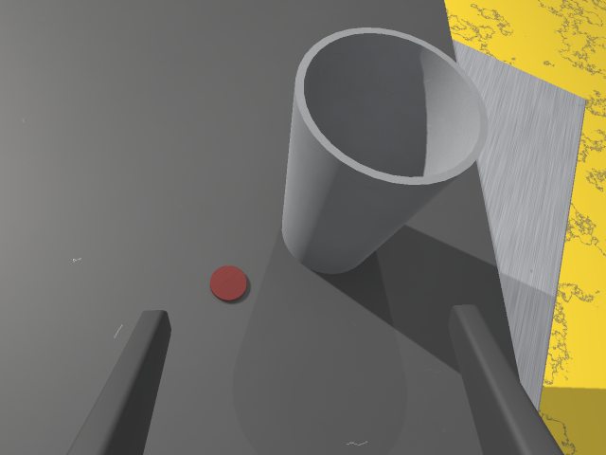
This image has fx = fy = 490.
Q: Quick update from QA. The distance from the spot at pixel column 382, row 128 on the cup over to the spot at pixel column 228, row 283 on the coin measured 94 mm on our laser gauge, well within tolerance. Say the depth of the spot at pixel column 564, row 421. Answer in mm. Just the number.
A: 850
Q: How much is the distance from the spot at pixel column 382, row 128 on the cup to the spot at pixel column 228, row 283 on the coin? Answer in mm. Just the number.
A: 94
